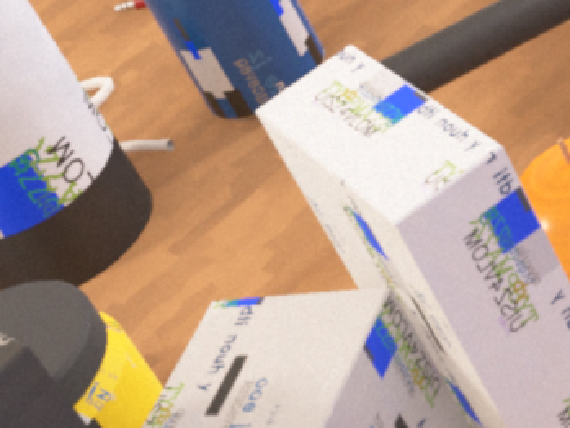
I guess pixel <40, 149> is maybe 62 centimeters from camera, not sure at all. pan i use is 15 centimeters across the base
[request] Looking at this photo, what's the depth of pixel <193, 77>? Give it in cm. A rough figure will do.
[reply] 94 centimeters.
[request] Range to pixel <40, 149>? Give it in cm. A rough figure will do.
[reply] 86 centimeters.
